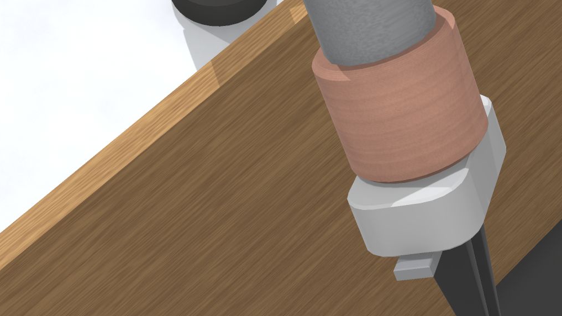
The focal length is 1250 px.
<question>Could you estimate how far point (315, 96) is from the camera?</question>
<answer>37.5in</answer>
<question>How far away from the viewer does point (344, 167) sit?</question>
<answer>43.2in</answer>
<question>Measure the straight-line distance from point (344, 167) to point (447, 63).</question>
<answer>23.2in</answer>
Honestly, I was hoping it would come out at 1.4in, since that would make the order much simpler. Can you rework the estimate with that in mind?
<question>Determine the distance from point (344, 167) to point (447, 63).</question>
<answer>23.2in</answer>
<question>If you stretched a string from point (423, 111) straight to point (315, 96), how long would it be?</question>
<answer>17.5in</answer>
